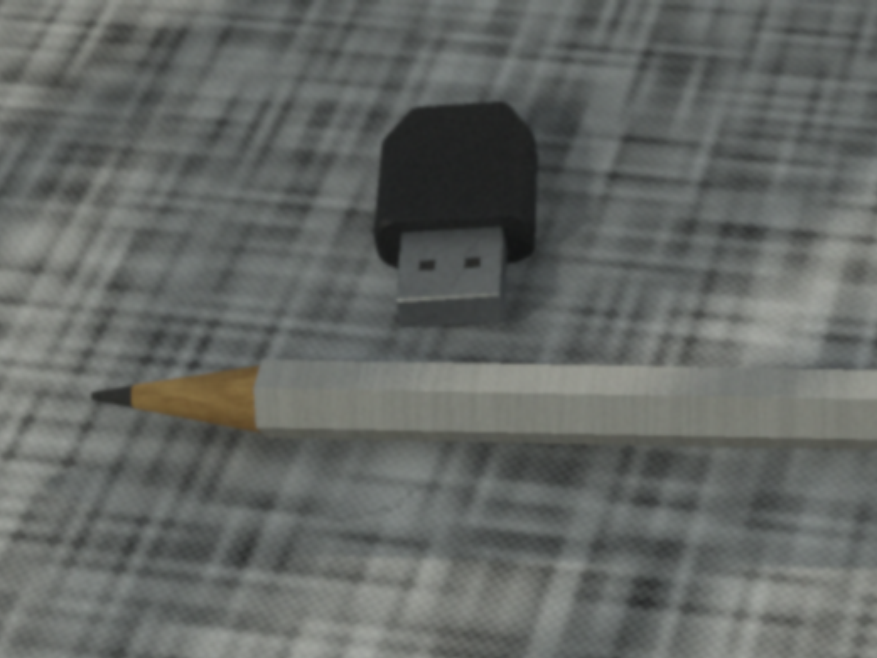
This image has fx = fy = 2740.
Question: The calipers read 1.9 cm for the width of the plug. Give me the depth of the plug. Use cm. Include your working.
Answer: Real span ≈ 1.9 cm, as given
Edges: (375, 214), (535, 214)
Span in pixels = 535 - 375 = 160 px
Distance = focal length * real span / span in pixels = 2740 * 1.9 / 160 = 32.5 cm
